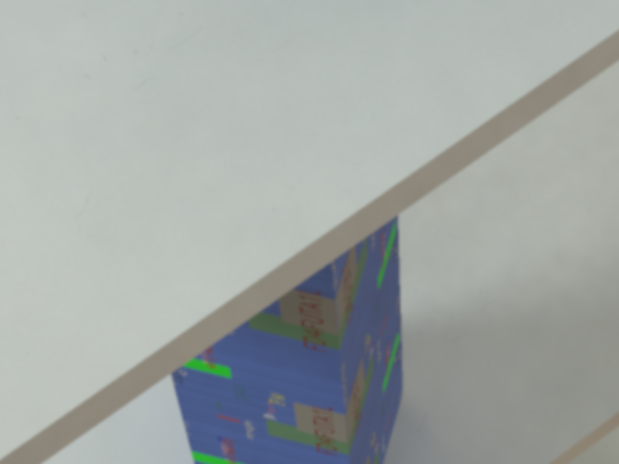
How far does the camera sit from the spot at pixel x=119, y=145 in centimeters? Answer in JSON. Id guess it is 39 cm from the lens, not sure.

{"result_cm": 44.7}

